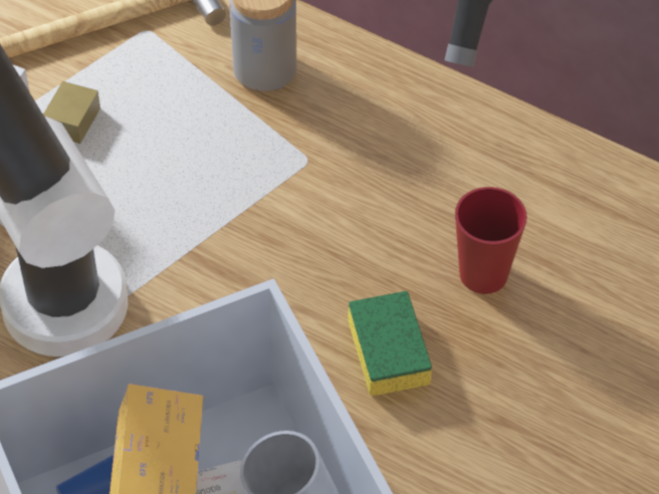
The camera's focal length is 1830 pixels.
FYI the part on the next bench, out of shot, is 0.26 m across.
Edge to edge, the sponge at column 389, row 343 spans 0.07 m.
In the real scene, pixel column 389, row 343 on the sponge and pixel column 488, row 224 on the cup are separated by 0.18 m, point to point.
